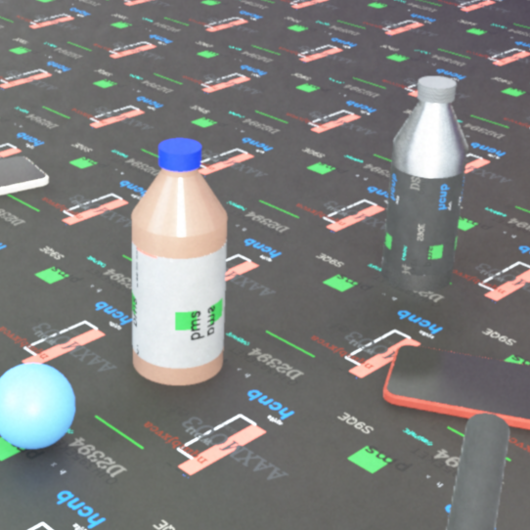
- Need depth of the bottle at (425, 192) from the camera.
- 997 millimeters
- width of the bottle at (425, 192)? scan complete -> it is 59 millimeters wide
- 59 millimeters
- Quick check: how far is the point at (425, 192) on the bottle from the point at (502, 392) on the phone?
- 190 millimeters
